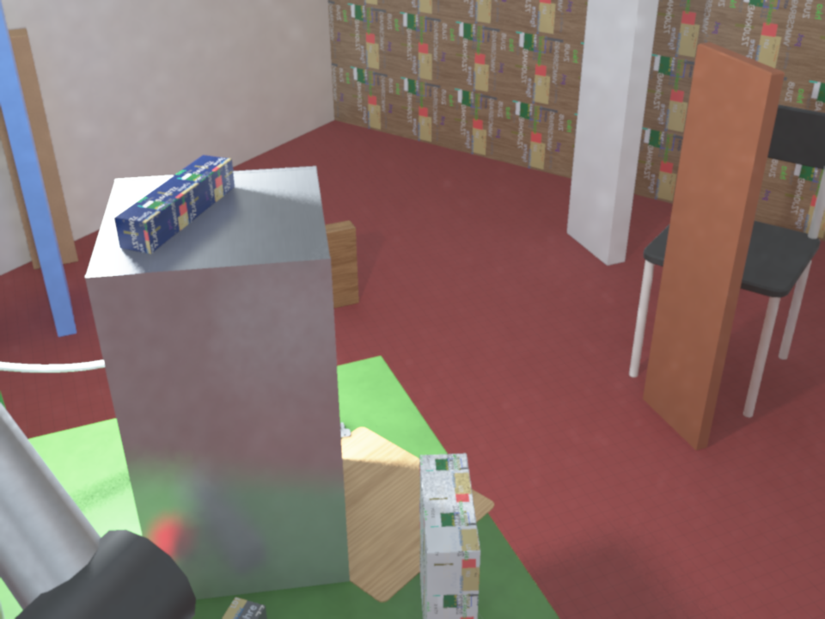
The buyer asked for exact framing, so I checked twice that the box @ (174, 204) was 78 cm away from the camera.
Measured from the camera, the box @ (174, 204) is 78 cm away.
